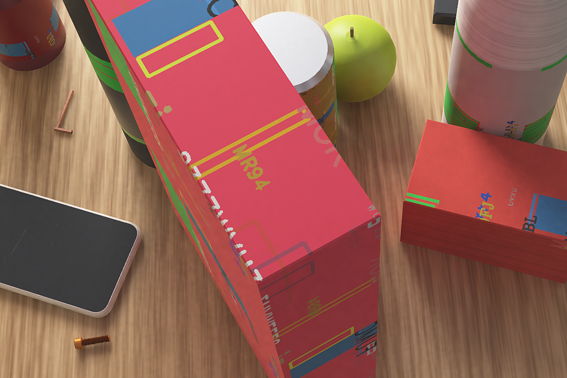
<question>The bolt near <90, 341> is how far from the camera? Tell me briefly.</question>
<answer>In camera coordinates, the bolt near <90, 341> has a depth of 69.6 cm.</answer>
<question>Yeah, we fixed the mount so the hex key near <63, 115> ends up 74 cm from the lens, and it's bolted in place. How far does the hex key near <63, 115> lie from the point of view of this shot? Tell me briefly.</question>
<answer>In camera coordinates, the hex key near <63, 115> has a depth of 74 cm.</answer>
